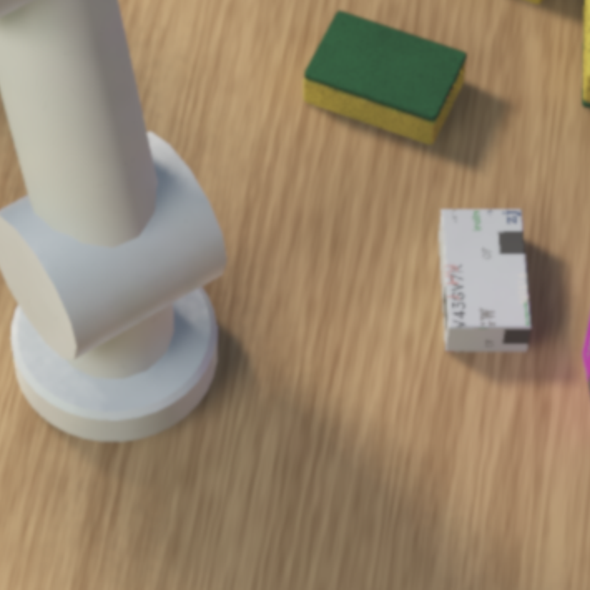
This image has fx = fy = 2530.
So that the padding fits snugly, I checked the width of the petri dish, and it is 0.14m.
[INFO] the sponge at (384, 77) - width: 0.07m
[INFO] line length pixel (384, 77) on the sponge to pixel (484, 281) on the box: 0.18m
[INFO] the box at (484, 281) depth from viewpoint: 1.64m
